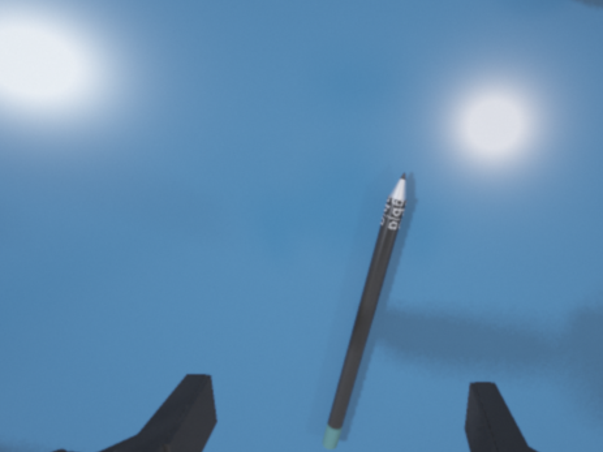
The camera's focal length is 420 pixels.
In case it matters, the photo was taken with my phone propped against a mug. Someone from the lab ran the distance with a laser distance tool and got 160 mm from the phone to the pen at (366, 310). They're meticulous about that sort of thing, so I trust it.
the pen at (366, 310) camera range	160 mm.
